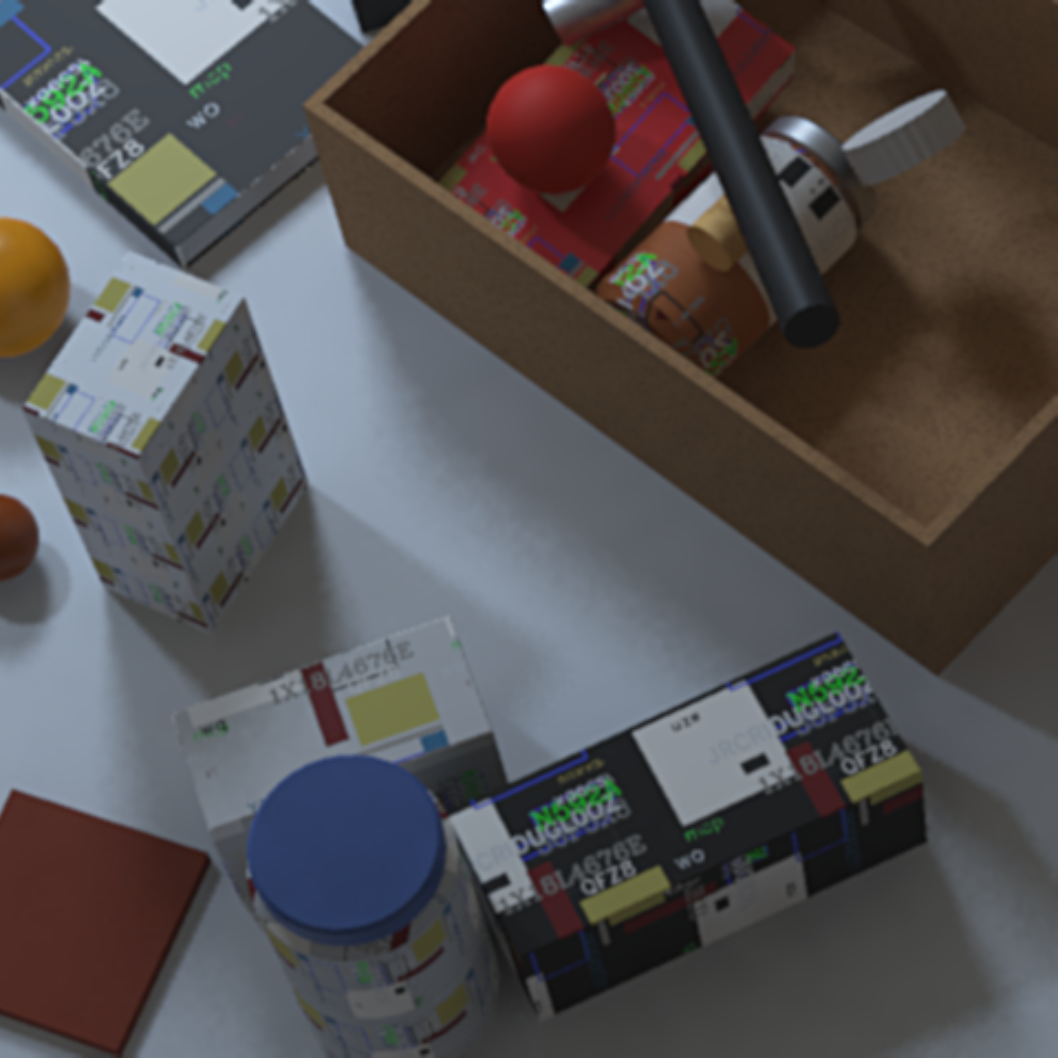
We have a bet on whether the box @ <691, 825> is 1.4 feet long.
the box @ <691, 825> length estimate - 0.6 feet.
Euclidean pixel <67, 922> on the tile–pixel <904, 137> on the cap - 1.7 feet.
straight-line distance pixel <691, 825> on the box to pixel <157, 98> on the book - 1.7 feet.
